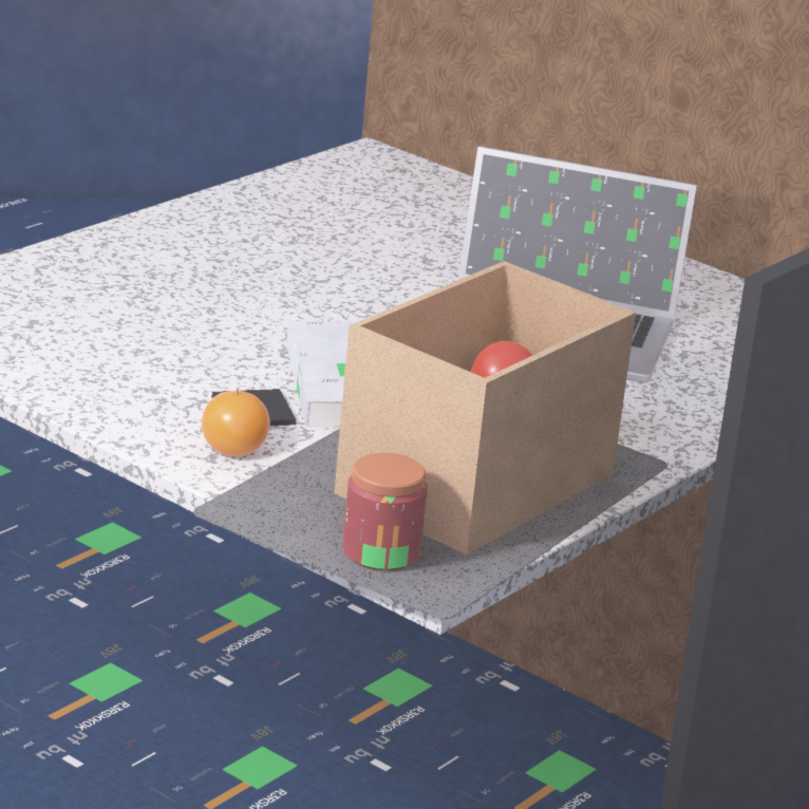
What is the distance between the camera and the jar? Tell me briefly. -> The jar is at a depth of 2.82 m.
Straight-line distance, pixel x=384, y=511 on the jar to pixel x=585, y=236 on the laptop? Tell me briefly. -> The distance from pixel x=384, y=511 on the jar to pixel x=585, y=236 on the laptop is 0.87 m.
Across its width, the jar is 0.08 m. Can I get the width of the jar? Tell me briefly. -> The width across the jar works out to 0.08 m.
